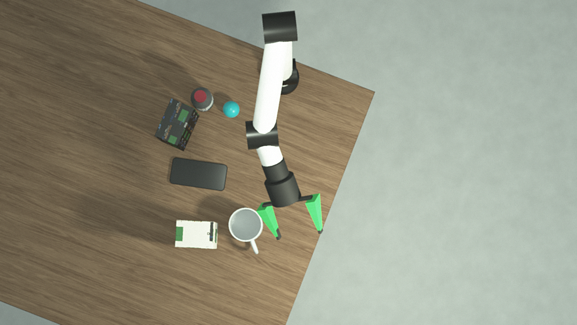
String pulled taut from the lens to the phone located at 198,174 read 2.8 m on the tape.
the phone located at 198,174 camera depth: 2.8 m
